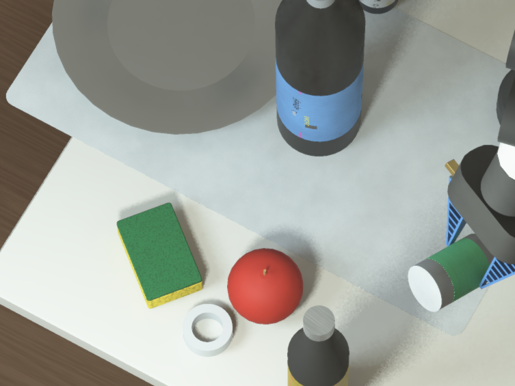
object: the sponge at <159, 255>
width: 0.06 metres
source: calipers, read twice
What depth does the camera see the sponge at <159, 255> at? About 2.95 metres
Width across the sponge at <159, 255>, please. 0.06 metres
